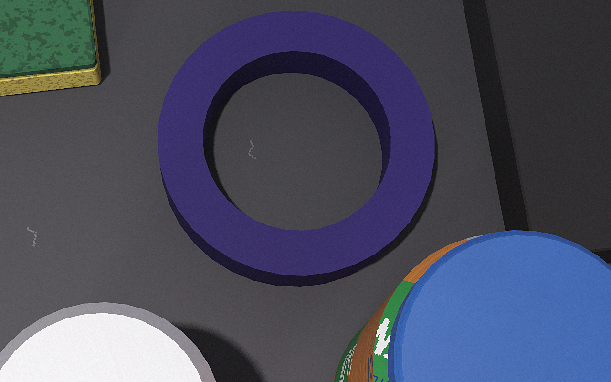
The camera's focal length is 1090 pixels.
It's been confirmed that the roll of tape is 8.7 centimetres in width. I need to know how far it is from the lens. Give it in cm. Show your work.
Physical size ≈ 8.7 cm (from the question)
Endpoints: (176, 73), (410, 221)
Apparent size = √((410 − 176)² + (221 − 73)²) = 277 px
Distance from the camera = focal length × physical size ÷ apparent size = 1090 × 8.7 ÷ 277 = 34.2 cm
